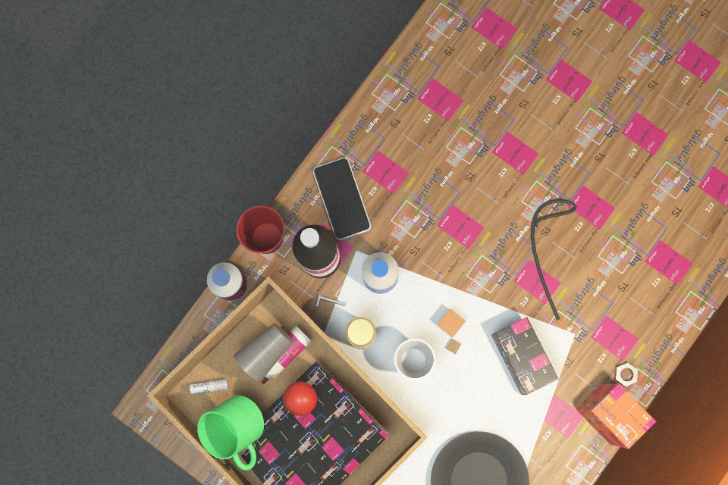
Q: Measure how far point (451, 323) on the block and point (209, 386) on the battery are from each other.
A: 1.5 ft or so.
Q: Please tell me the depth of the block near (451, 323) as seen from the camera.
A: The camera is 6.7 ft from the block near (451, 323).
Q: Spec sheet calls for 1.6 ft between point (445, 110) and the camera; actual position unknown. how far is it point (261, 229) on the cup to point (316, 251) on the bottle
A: Roughly 0.9 ft in a straight line.
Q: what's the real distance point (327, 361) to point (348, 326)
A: I'd say 0.5 ft.
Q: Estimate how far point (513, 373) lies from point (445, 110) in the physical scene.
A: Roughly 1.7 ft in a straight line.
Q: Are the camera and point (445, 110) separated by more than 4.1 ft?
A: Yes
